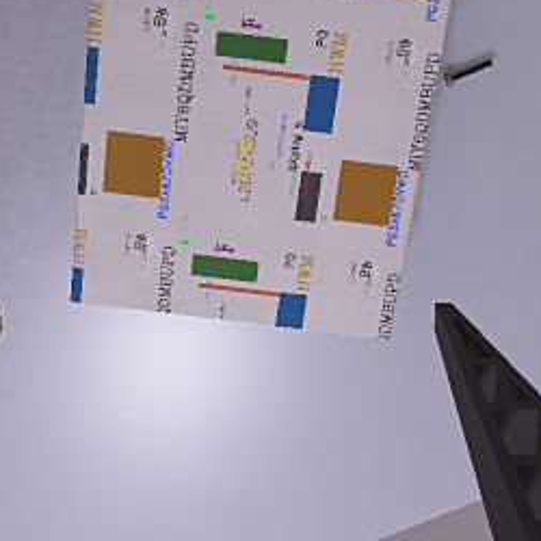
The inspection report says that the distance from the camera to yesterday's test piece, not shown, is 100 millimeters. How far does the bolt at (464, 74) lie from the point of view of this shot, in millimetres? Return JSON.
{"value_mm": 351}
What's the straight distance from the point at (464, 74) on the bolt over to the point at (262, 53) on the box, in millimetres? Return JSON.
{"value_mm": 85}
